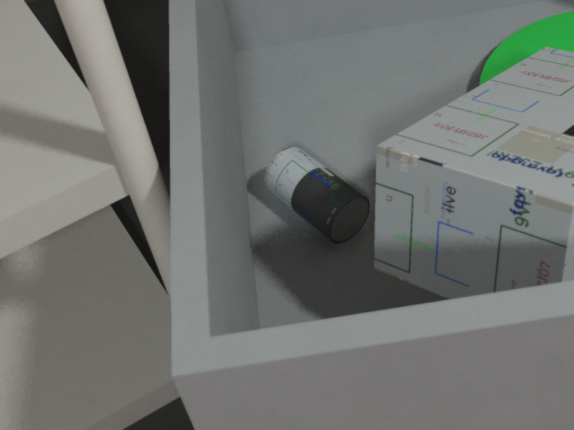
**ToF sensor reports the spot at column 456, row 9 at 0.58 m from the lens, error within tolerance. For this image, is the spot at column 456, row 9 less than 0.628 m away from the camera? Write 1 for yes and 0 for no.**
1

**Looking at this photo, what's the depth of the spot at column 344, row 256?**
0.455 m

